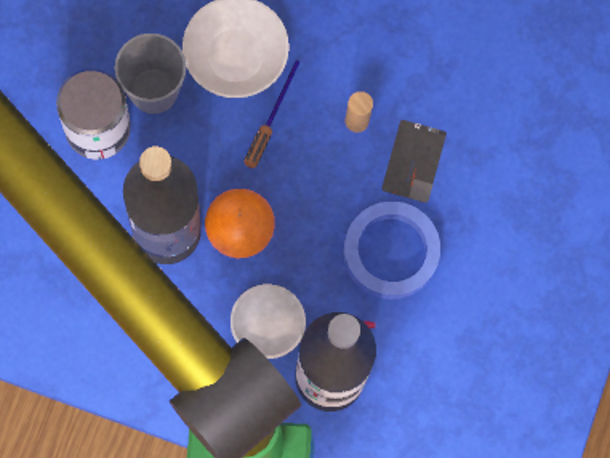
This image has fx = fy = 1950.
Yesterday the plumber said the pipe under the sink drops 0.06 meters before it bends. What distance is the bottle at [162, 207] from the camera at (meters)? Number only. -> 1.94
